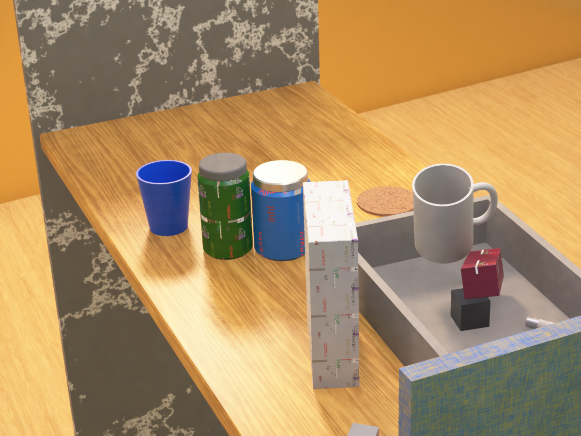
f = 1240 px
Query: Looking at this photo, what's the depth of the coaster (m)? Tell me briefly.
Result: The depth is 1.98 m.
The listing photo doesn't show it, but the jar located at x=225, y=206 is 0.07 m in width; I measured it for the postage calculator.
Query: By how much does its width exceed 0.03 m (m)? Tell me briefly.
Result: Going by the figure you gave, it's 0.04 m.
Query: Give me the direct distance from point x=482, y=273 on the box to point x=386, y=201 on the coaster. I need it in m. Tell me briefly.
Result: Straight line: 0.43 m.
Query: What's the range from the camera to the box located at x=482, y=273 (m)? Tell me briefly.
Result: Depth: 1.47 m.
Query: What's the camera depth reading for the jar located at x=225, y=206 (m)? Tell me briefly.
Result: 1.7 m.
